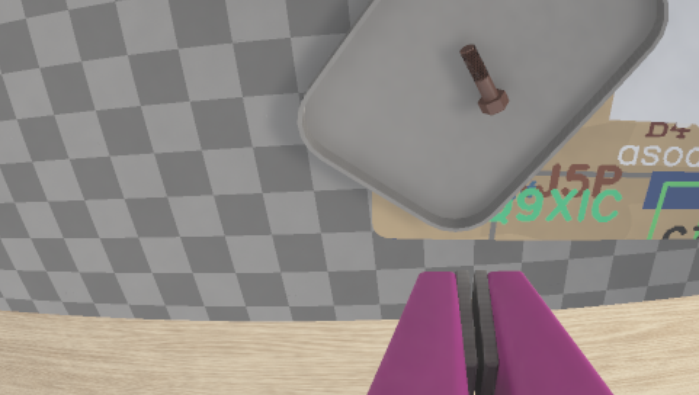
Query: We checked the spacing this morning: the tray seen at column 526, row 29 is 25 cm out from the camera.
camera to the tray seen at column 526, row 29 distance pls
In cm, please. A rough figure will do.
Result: 25 cm
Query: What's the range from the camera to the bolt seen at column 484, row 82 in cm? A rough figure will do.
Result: 26 cm
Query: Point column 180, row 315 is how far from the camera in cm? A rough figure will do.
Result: 38 cm
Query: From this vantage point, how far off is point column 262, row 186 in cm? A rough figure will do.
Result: 31 cm
